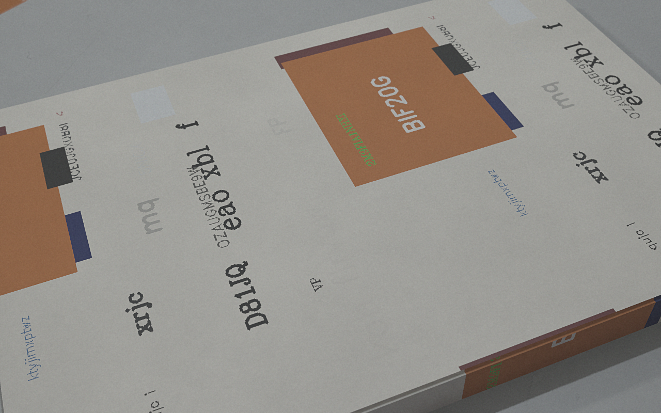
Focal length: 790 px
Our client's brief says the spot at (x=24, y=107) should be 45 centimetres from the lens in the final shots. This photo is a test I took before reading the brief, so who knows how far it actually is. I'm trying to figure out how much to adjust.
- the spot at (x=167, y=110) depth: 27 centimetres
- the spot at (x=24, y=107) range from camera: 27.3 centimetres
